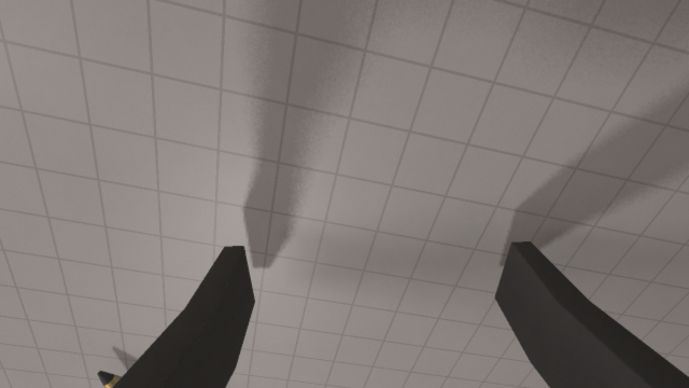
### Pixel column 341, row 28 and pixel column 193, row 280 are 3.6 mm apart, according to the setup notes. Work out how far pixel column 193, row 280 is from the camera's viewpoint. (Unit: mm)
Roughly 106 mm.

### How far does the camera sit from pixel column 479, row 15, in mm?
Roughly 70 mm.

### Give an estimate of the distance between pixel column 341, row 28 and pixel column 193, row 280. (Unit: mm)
I think there's been a mix-up: it looks like 89 mm, not 3.6 mm.

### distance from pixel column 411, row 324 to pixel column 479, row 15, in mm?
Roughly 98 mm.

